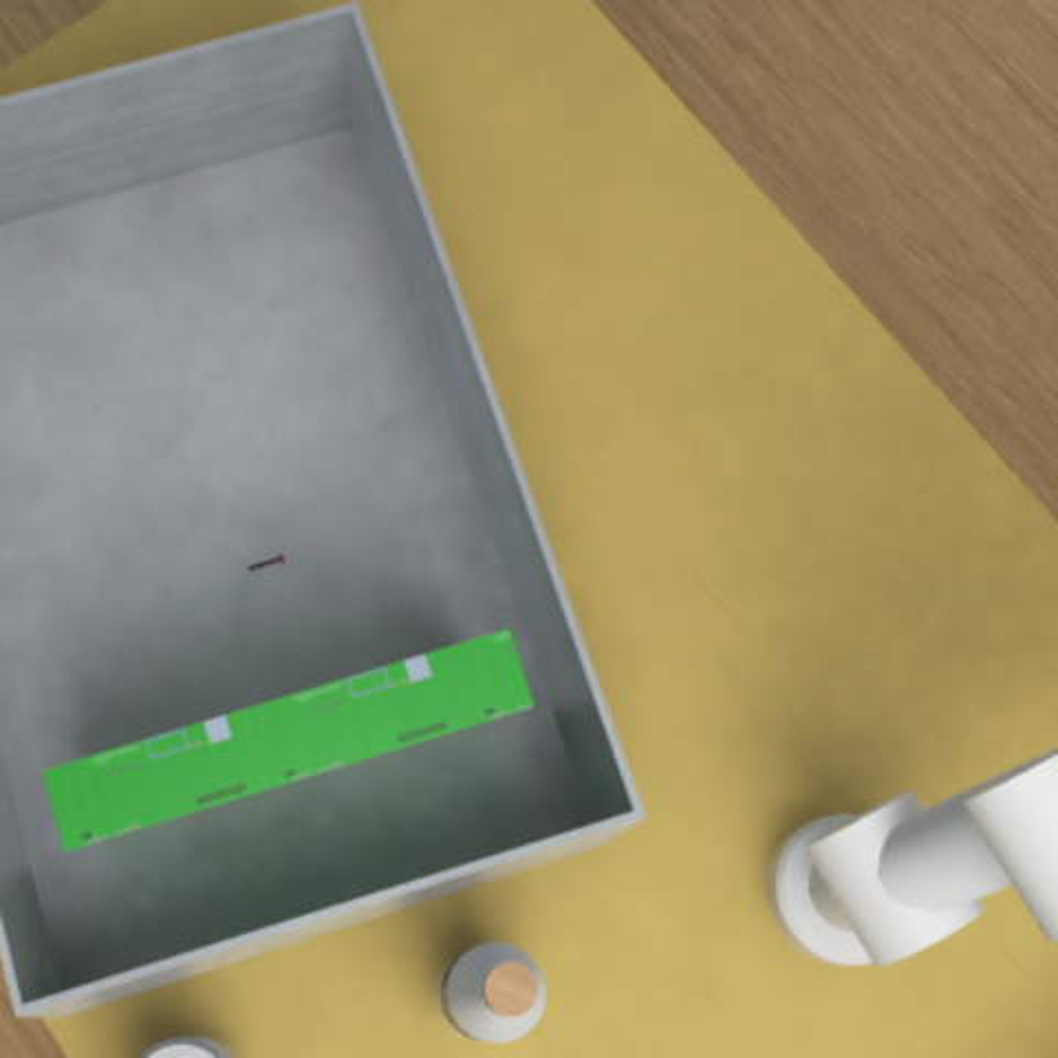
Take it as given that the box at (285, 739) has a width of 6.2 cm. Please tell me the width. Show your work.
Actual size ≈ 6.2 cm (as stated)
So the width is 6.2 cm.
